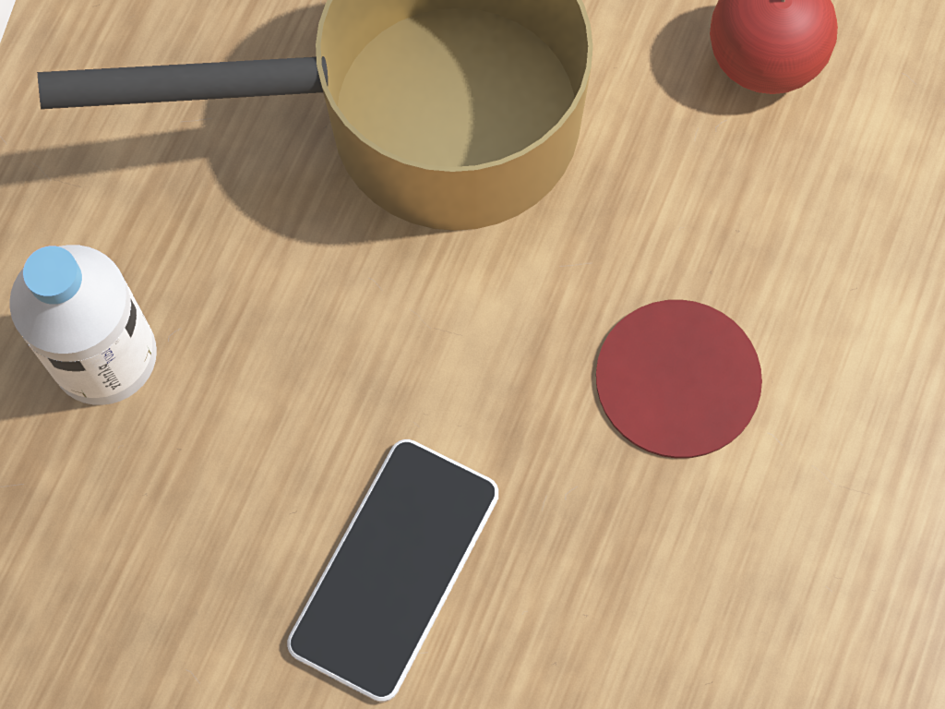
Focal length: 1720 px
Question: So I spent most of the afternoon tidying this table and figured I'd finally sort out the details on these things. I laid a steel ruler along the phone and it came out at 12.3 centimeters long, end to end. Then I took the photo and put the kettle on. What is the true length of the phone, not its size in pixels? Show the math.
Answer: Actual span = 12.3 cm (as stated)
There's nothing to calculate: the length is 12.3 cm.
